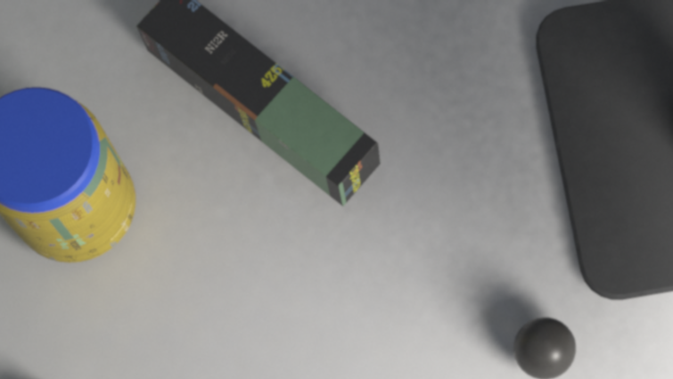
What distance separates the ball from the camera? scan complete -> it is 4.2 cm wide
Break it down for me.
Physical size = 4.2 cm, as given
Endpoints: (516, 334), (572, 362)
Size in the image = √((572 - 516)² + (362 - 334)²) = 63 px
Focal length ≈ 1610 px
Distance = focal length · physical size / size in the image = 1610 · 4.2 / 63 = 107.3 cm
